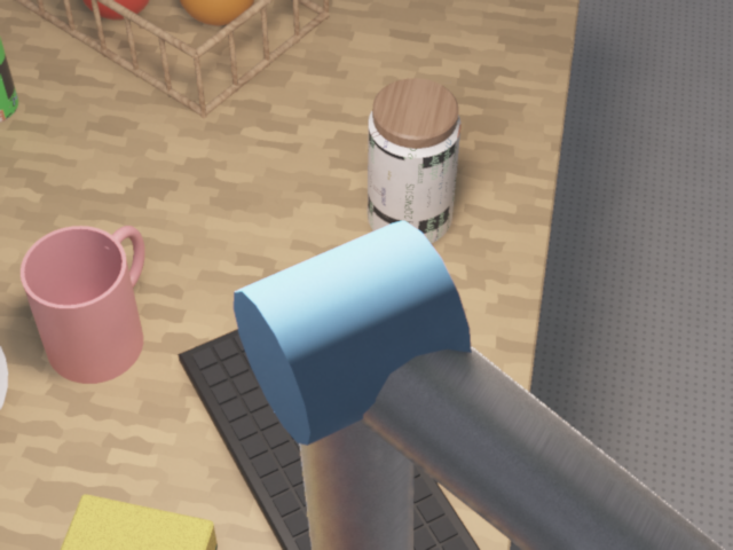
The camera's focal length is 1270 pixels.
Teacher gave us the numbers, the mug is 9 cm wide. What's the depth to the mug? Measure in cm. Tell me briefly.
111 cm.
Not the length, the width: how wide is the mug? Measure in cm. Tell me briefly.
9 cm wide.
